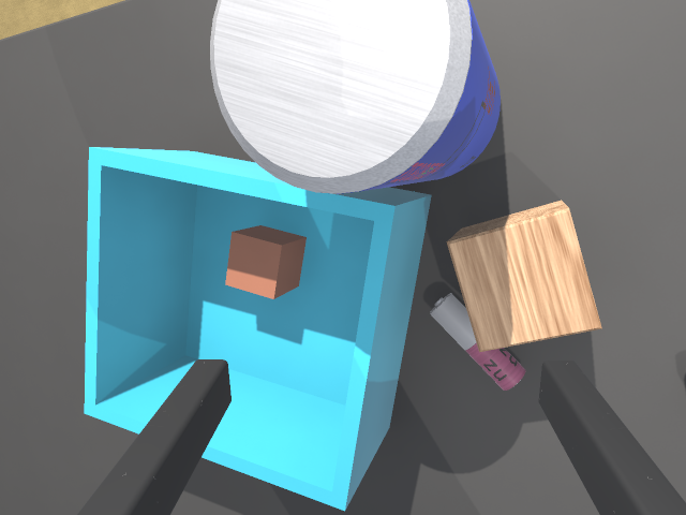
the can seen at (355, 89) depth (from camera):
11.1 cm
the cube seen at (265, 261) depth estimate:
23.4 cm
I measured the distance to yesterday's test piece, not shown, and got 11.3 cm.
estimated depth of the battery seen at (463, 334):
22.2 cm
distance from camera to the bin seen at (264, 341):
27.5 cm
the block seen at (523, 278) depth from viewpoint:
17.8 cm
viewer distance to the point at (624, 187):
20 cm
